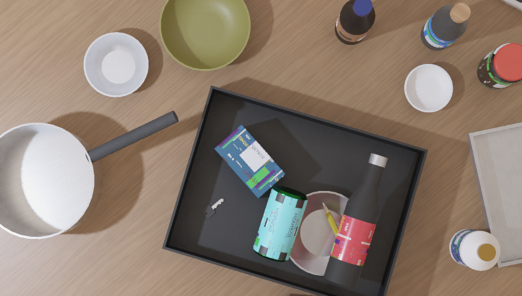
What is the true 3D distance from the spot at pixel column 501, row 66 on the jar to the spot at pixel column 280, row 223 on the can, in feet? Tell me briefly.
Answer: It's about 1.5 feet.
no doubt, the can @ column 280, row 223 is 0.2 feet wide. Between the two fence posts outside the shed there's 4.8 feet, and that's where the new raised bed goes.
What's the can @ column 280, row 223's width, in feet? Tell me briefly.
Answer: 0.2 feet wide.
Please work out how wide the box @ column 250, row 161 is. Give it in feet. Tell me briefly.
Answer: 0.2 feet wide.
